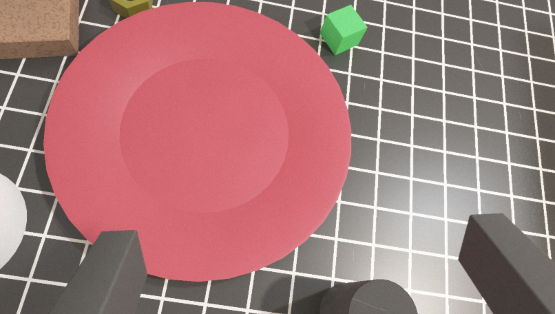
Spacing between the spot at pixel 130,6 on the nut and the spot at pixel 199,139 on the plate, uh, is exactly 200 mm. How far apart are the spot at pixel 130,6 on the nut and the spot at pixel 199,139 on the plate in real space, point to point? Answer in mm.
200 mm
